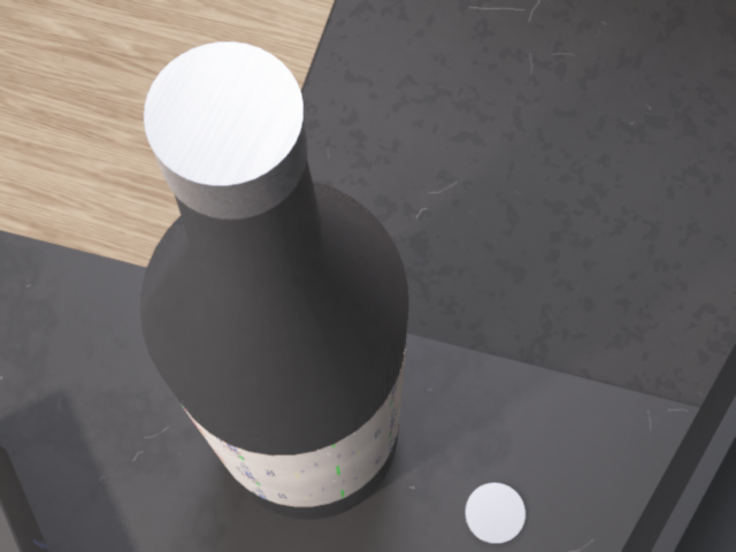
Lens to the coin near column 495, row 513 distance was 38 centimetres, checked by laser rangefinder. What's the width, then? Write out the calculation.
Distance ≈ 38.0 cm, as given
Edge pixels: (474, 491), (516, 534)
Apparent span = sqrt((516 - 474)^2 + (534 - 491)^2) = 60 px
Focal length ≈ 1160 px
Actual span = distance * apparent span / focal length = 38.0 * 60 / 1160 = 2.0 cm
